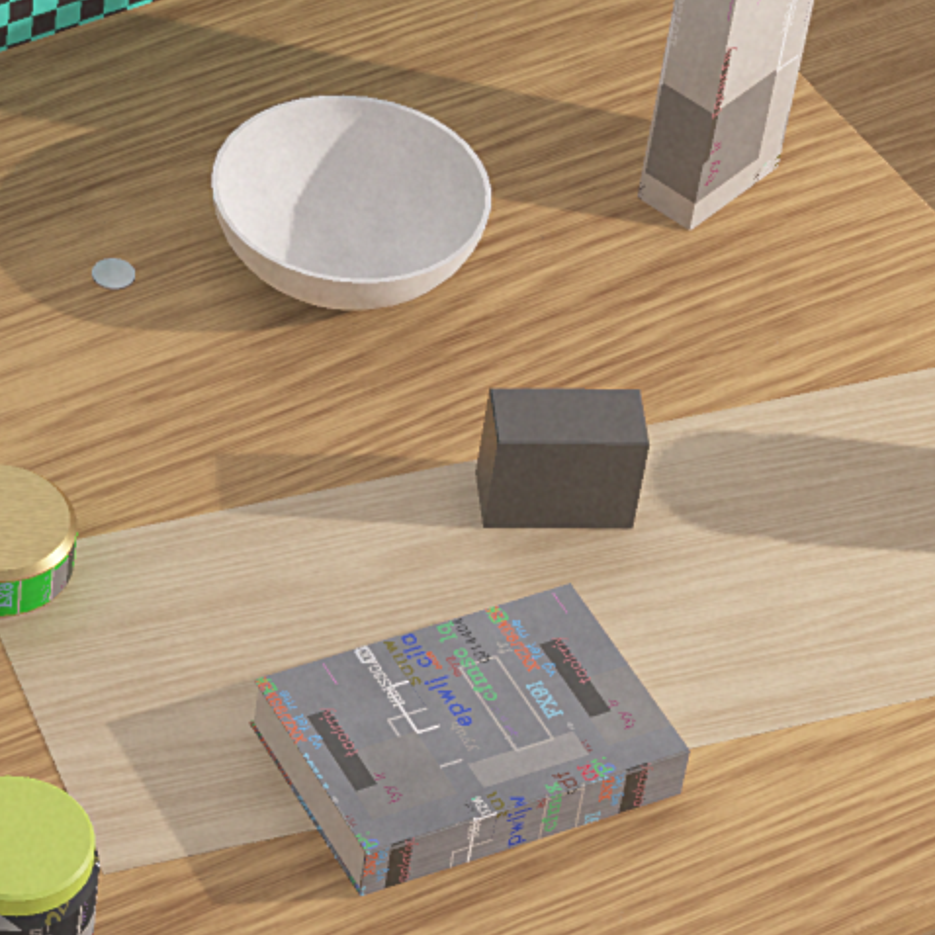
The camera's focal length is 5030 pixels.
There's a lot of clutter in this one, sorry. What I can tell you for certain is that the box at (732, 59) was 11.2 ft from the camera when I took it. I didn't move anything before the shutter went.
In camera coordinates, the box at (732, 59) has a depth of 11.2 ft.
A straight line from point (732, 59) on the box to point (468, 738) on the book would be 1.9 ft long.
